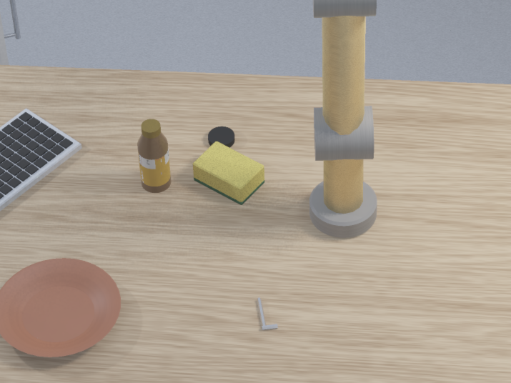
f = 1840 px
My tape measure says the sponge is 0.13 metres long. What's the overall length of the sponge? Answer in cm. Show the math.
Actual span ≈ 13.0 cm (given)
No estimate is needed, so the answer is 13.0 cm.
